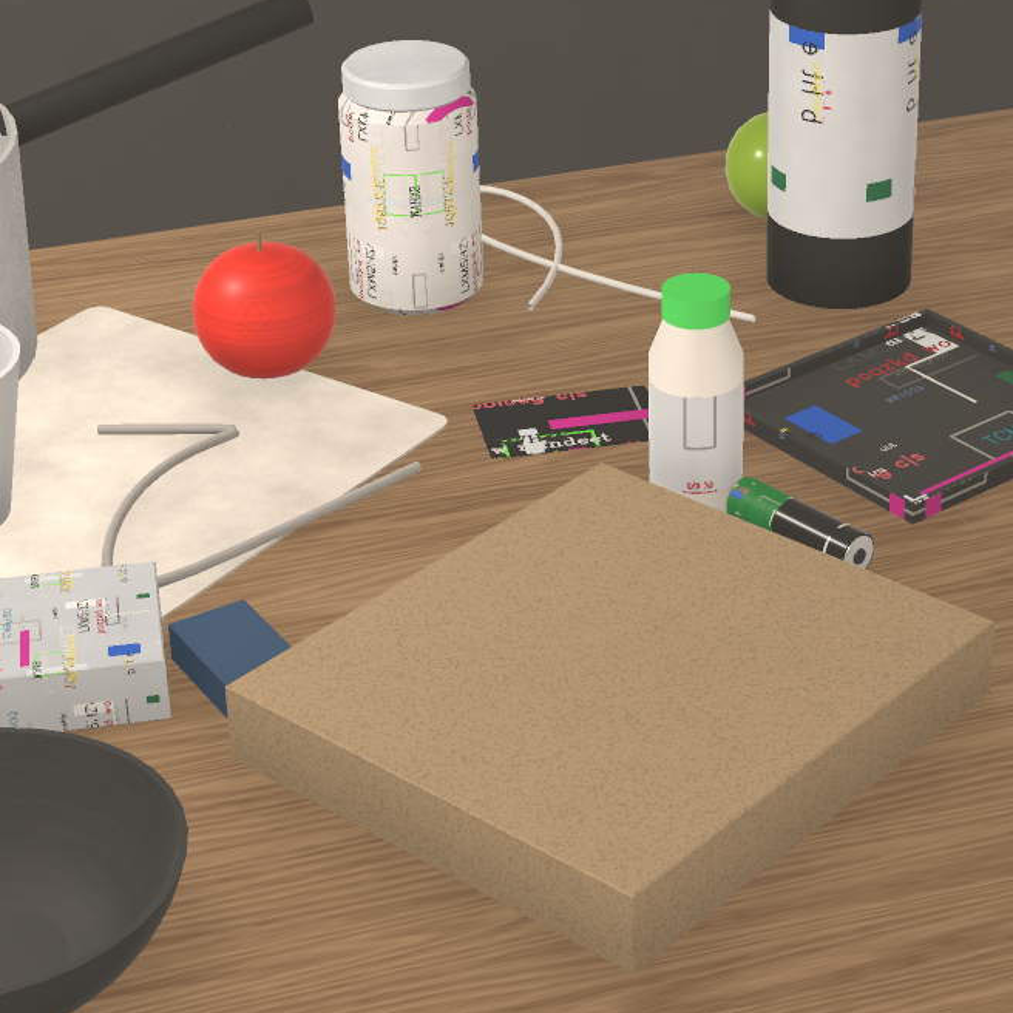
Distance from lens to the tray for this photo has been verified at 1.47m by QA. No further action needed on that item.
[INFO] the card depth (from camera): 1.47m
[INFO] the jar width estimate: 0.08m
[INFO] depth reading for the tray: 1.47m
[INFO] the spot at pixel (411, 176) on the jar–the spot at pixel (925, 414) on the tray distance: 0.31m
